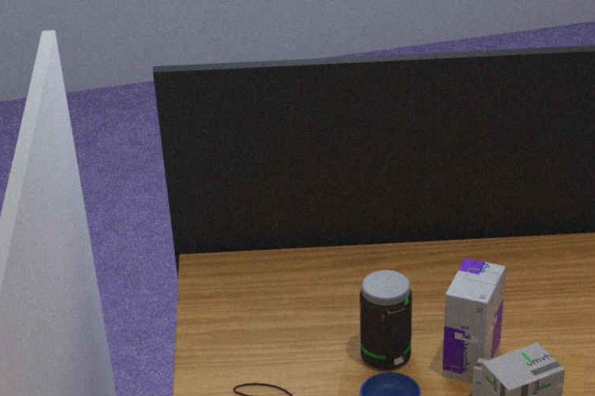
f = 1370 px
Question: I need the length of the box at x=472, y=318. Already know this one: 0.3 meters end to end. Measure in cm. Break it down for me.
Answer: Physical span = 30.0 cm (from the question)
There's nothing to calculate: the length is 30.0 cm.
